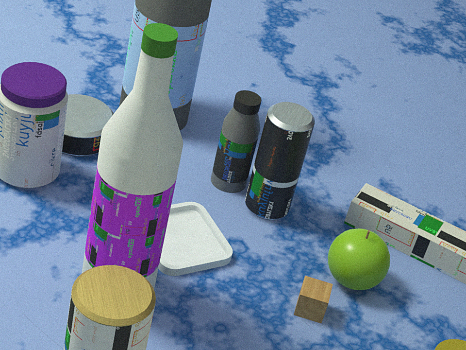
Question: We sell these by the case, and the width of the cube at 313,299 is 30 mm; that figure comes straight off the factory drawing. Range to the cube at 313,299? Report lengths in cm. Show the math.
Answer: Actual size = 3.0 cm, as given
Opposite edges: (299, 295), (327, 303)
Apparent size = √((327 − 299)² + (303 − 295)²) = 29 px
Focal length ≈ 1060 px
Distance from the camera = focal length × actual size ÷ apparent size = 1060 × 3.0 ÷ 29 = 109.7 cm
